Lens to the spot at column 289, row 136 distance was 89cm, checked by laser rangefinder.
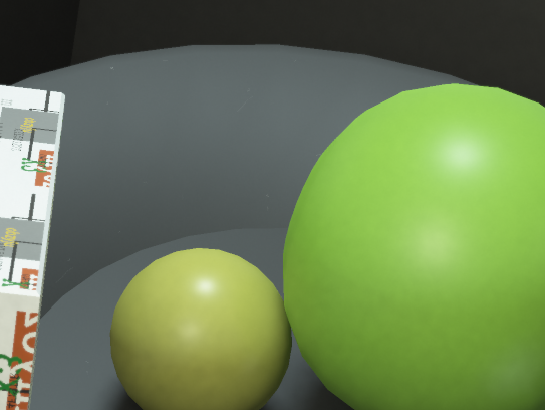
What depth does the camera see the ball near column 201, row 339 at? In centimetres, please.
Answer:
78.1
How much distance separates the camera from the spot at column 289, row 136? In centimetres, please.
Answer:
89
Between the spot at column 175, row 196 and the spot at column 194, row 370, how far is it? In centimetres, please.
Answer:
10.2
